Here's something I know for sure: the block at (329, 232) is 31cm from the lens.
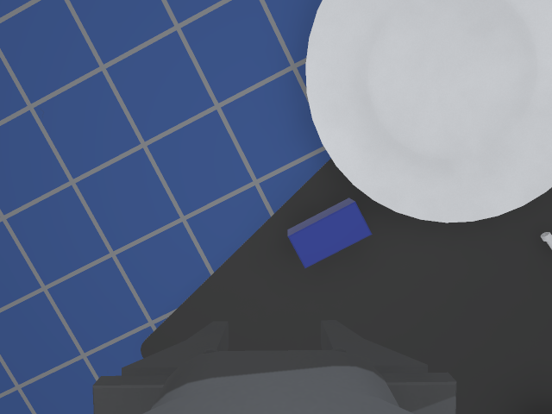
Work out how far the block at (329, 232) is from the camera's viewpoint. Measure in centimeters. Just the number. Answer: 31
